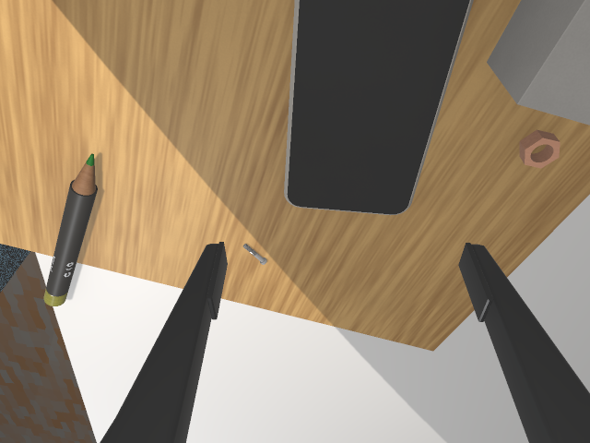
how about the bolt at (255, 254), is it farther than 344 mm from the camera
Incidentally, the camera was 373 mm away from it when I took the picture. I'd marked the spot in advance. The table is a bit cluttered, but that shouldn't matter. Yes
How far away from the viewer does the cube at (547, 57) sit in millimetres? 202 mm
